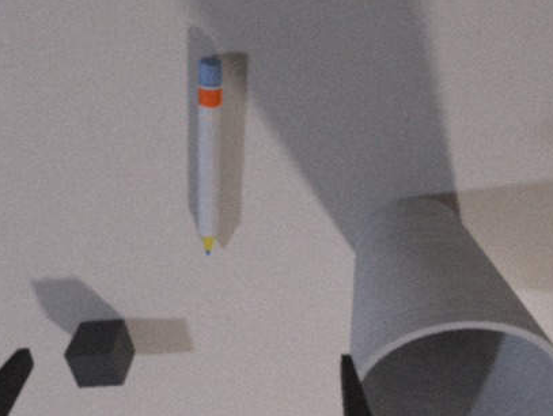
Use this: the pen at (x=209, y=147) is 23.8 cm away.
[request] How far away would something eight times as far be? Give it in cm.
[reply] 190.4 cm.
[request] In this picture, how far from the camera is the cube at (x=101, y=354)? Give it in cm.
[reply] 28.8 cm.
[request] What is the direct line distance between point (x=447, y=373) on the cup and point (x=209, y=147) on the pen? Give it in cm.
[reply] 14.8 cm.
